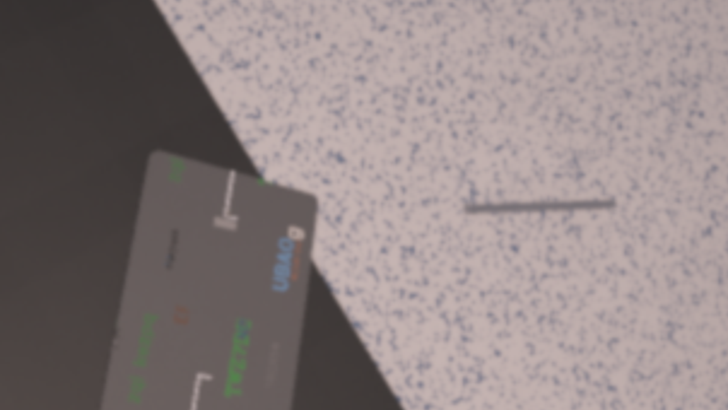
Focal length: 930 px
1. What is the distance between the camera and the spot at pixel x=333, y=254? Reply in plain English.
In camera coordinates, the spot at pixel x=333, y=254 has a depth of 0.283 m.
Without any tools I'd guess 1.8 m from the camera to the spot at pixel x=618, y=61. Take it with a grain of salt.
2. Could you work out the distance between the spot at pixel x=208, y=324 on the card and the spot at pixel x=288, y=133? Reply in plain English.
Measured in 3D, the distance from the spot at pixel x=208, y=324 on the card to the spot at pixel x=288, y=133 is 0.065 m.
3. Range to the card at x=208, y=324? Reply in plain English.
The camera is separated from the card at x=208, y=324 by 0.257 m.
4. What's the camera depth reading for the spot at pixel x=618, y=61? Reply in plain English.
The camera sees the spot at pixel x=618, y=61 at a depth of 0.359 m.
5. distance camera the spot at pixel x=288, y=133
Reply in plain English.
The spot at pixel x=288, y=133 sits 0.285 m from the camera.
